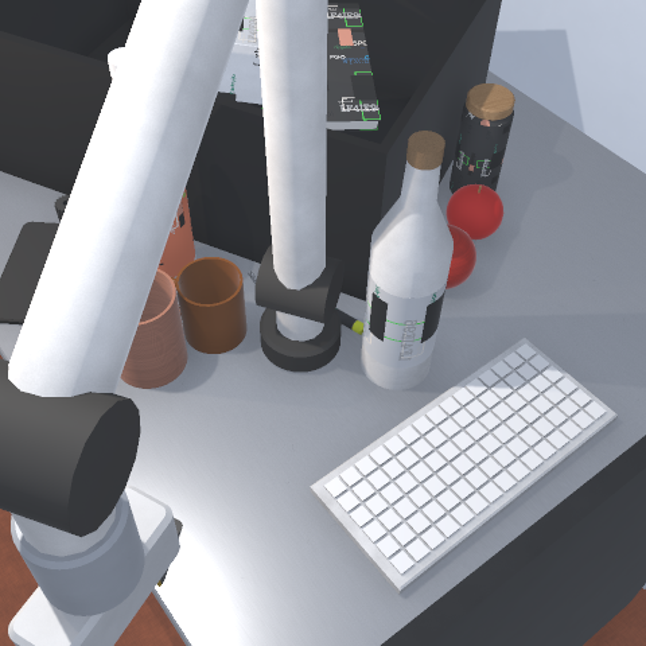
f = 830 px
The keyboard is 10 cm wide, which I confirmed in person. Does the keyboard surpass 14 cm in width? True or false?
false
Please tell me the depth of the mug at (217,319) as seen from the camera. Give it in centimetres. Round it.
66 cm
